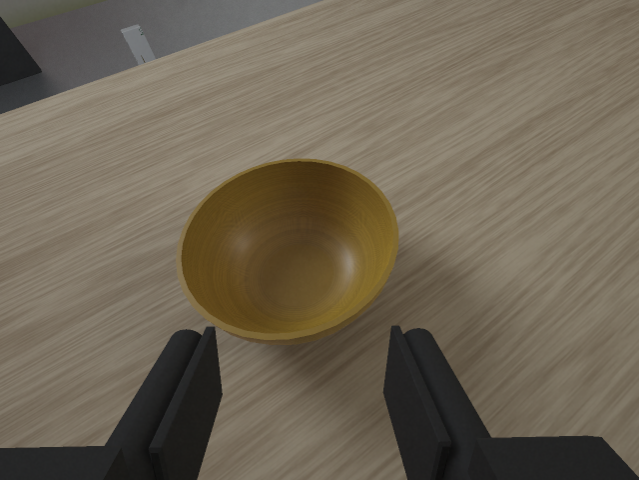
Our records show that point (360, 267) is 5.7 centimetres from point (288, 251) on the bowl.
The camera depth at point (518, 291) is 20.6 centimetres.
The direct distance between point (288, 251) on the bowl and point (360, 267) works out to 5.7 centimetres.
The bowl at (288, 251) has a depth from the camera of 23.6 centimetres.
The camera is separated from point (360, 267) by 21.2 centimetres.
